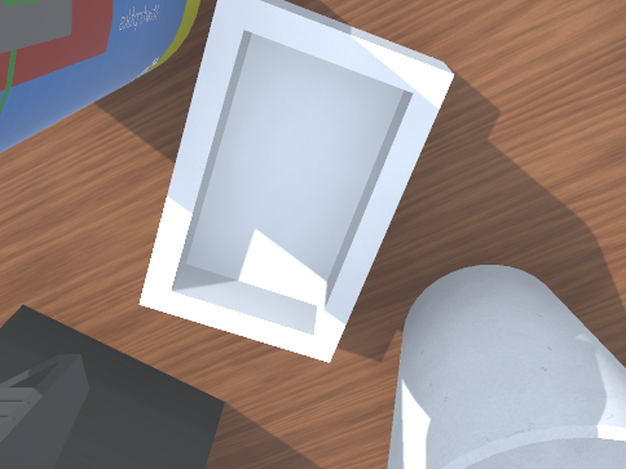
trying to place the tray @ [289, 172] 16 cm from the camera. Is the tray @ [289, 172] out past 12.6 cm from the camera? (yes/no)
yes
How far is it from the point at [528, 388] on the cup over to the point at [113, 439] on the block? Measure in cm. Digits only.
12.3
